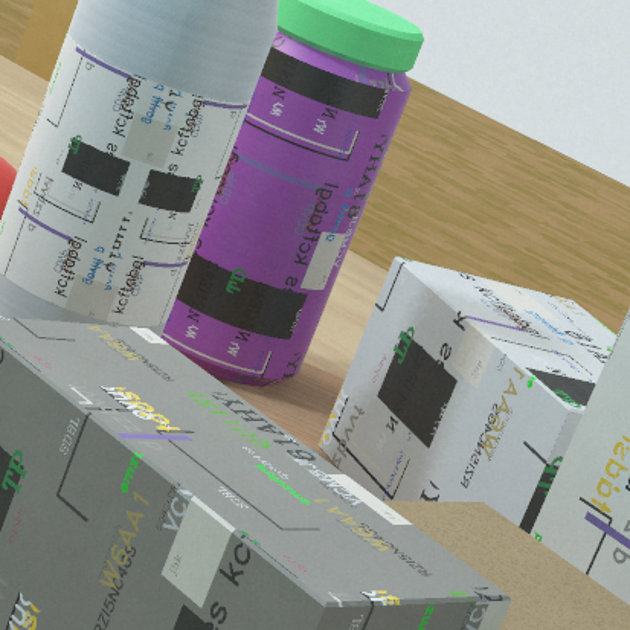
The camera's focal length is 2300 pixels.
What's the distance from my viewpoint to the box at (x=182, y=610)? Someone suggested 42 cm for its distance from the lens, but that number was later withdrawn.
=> 49 cm
